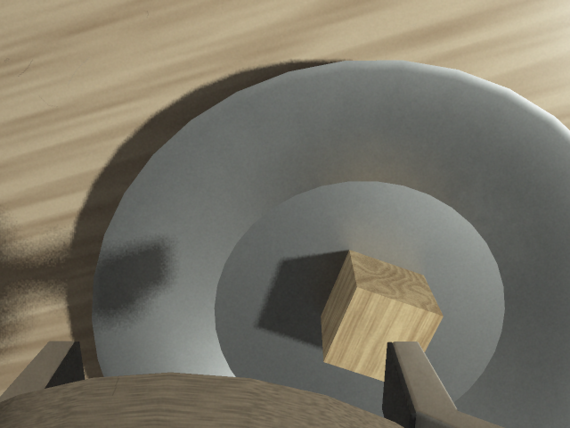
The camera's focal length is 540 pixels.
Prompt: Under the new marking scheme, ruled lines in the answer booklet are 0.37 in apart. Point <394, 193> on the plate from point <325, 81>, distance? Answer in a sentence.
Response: Measured in 3D, the distance from point <394, 193> on the plate to point <325, 81> is 2 in.

